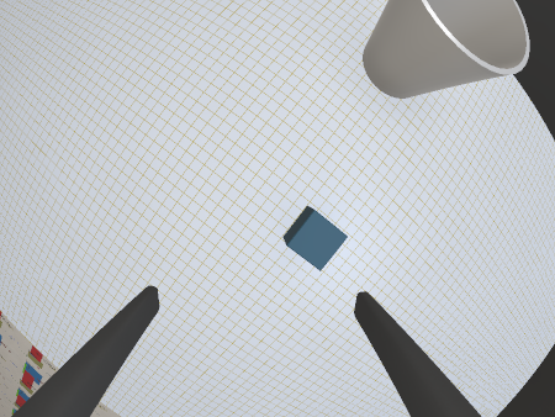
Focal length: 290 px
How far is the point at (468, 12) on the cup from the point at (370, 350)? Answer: 269 mm.
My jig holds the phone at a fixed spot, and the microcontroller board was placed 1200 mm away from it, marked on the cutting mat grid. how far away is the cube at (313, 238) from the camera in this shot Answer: 178 mm.
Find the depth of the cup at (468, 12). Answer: 127 mm.
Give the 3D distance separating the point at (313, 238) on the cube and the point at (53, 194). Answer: 213 mm.
